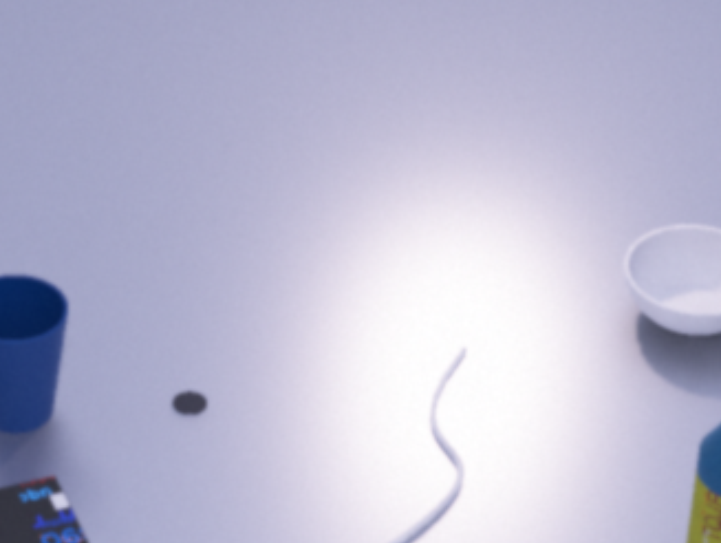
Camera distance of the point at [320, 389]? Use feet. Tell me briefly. Close to 8.9 ft.
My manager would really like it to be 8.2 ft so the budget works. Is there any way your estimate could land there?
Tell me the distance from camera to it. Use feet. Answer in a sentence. It's 8.9 ft away.
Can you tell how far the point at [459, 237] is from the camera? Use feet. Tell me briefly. About 9.4 ft.
